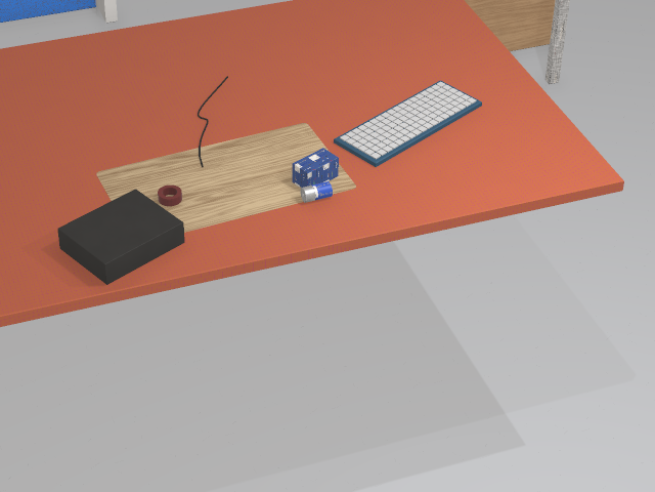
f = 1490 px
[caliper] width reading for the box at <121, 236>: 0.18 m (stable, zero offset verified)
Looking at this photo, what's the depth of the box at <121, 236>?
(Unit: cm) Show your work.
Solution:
Real size = 18.0 cm (your figure)
Edge pixels: (76, 260), (165, 211)
Size in pixels = √((165 - 76)² + (260 - 211)²) = 102 px
Distance = focal length · real size / size in pixels = 1490 · 18.0 / 102 = 262.9 cm
